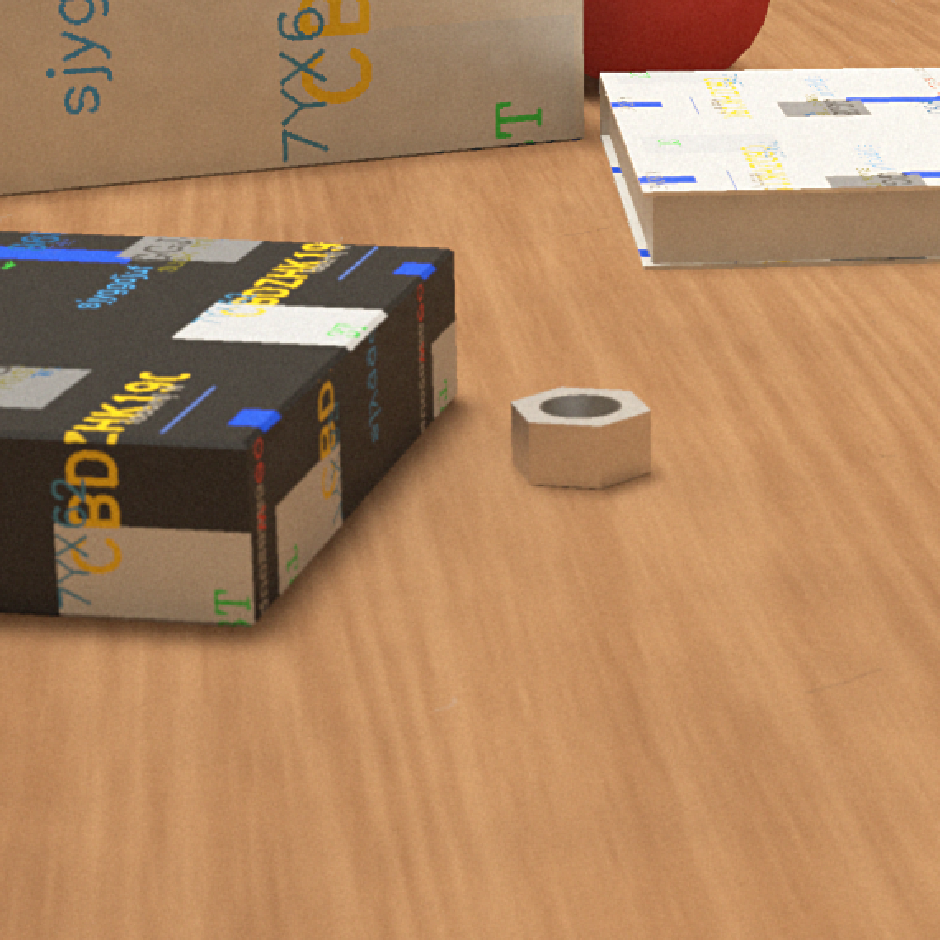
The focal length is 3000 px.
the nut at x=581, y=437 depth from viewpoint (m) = 0.452
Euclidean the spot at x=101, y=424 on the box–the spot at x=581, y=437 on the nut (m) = 0.081
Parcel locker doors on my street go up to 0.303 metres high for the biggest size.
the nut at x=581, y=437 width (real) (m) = 0.021
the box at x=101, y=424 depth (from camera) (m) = 0.397
